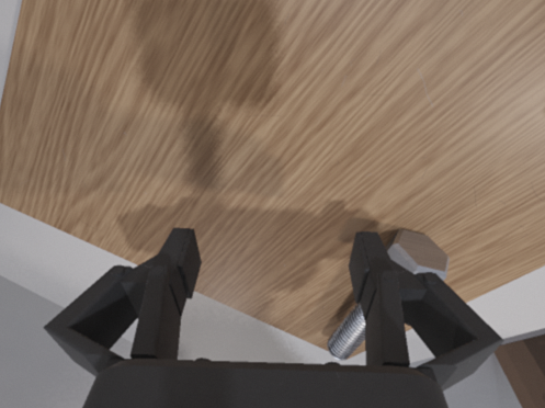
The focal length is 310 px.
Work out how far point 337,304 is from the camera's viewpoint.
about 0.235 m

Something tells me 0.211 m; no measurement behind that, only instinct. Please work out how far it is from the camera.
about 0.235 m

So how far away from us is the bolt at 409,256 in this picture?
about 0.165 m

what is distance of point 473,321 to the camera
about 0.099 m

